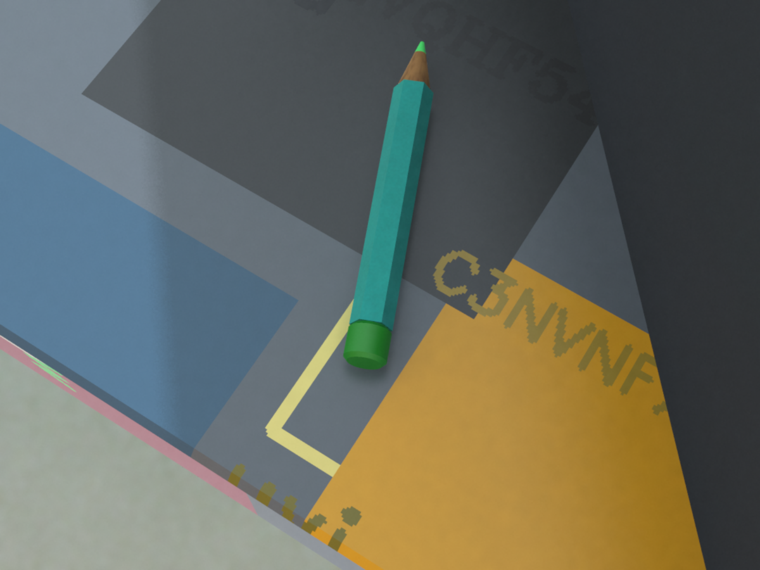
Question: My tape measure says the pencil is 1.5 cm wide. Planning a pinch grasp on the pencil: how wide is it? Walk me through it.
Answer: True size = 1.5 cm (as stated)
No estimate is needed, so the answer is 1.5 cm.
